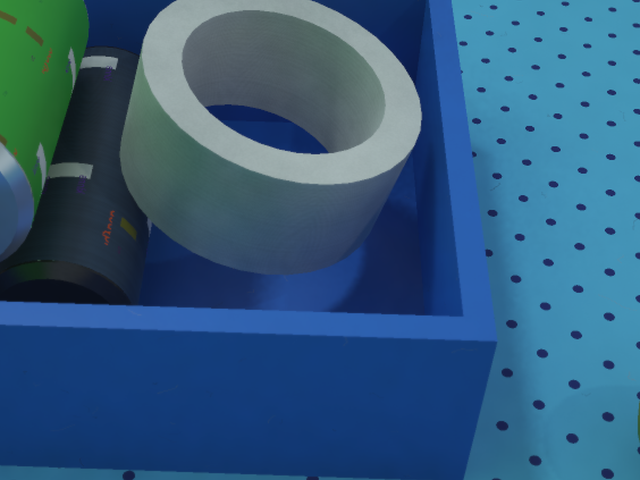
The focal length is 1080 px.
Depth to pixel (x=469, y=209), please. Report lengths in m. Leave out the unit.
0.357
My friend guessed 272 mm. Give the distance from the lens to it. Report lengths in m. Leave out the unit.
0.357
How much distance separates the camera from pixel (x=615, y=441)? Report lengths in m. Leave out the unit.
0.384
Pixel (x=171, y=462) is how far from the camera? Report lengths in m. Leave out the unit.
0.363
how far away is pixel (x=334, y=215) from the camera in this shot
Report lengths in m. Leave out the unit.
0.374
